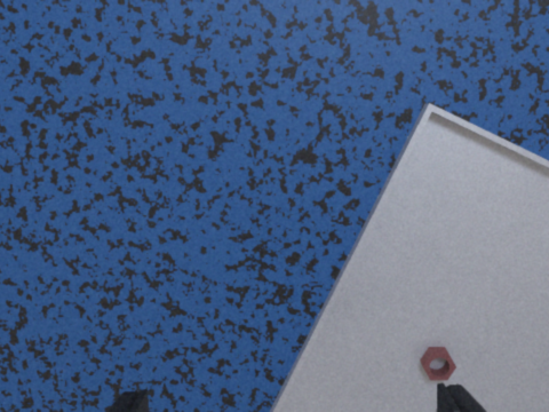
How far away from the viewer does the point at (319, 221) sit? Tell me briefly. 29.6 cm from the camera.
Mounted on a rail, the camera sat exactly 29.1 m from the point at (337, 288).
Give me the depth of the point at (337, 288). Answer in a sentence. I think there's been a mix-up: it looks like 29.1 cm, not 29.1 m.
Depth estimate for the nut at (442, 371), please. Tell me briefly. Depth: 29.9 cm.
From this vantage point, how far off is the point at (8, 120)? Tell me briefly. Maybe 29.8 cm.
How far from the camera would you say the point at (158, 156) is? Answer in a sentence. The point at (158, 156) sits about 29.6 cm away.
